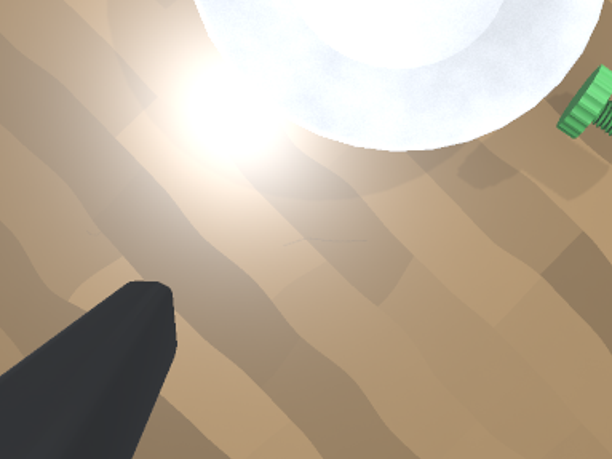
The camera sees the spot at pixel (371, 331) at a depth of 32.5 centimetres.
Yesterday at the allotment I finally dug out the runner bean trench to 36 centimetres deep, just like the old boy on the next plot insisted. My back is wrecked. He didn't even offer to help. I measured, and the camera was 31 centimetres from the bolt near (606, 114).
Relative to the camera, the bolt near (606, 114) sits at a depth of 31 centimetres.
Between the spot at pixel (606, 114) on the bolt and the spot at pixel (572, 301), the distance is 7.3 centimetres.
